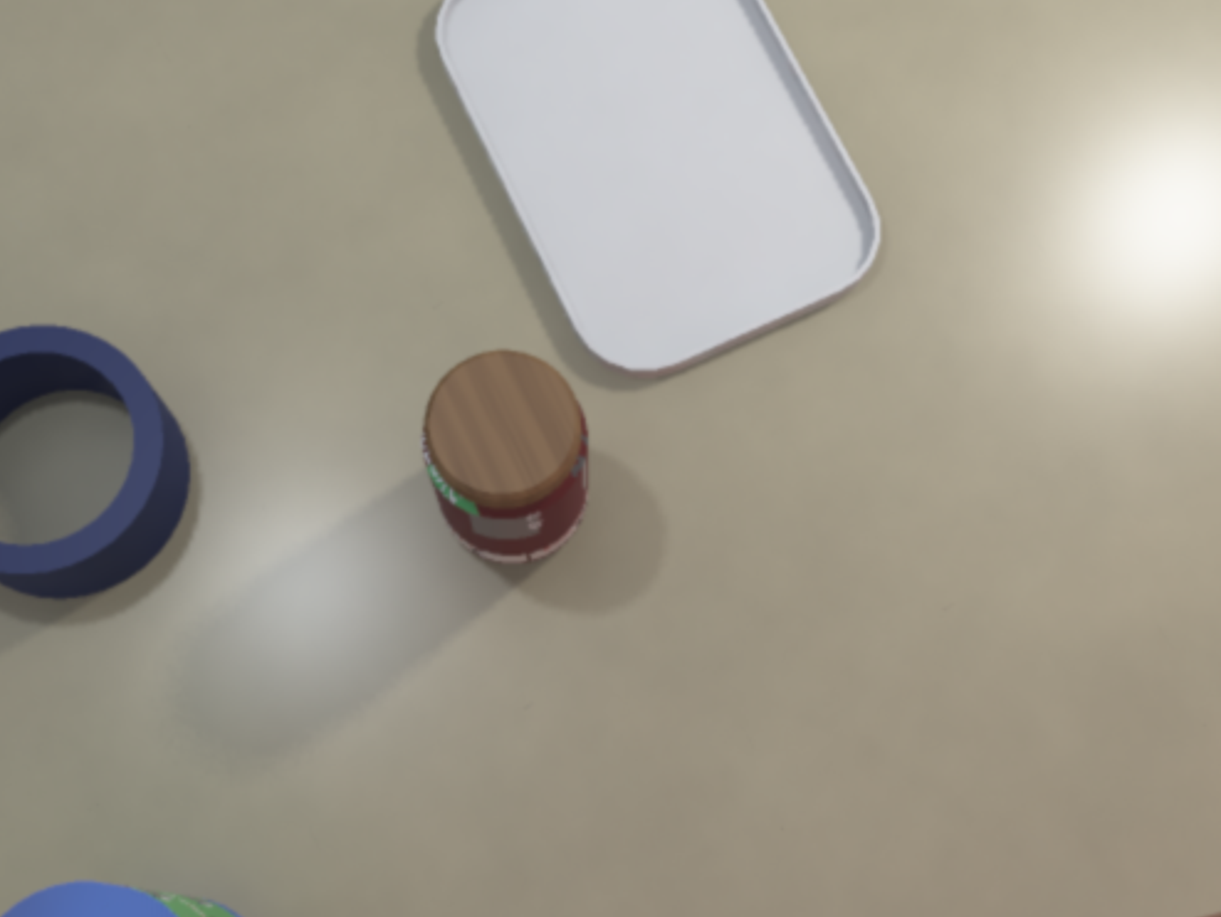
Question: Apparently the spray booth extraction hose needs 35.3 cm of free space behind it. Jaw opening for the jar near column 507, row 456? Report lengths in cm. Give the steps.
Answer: Depth ≈ 62.2 cm
Opposite edges: (423, 457), (587, 457)
Apparent span = 587 - 423 = 164 px
Focal length ≈ 1790 px
True span = depth × apparent span / focal length = 62.2 × 164 / 1790 = 5.7 cm
